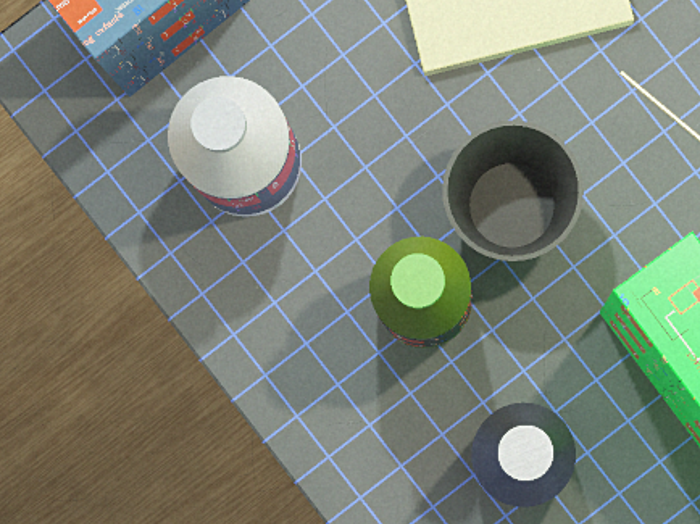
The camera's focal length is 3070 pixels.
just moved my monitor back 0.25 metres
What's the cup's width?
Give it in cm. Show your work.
Depth ≈ 182.1 cm
Endpoints: (442, 191), (583, 191)
Size in the image = 583 − 442 = 141 px
True size = depth × size in the image / focal length = 182.1 × 141 / 3070 = 8.4 cm
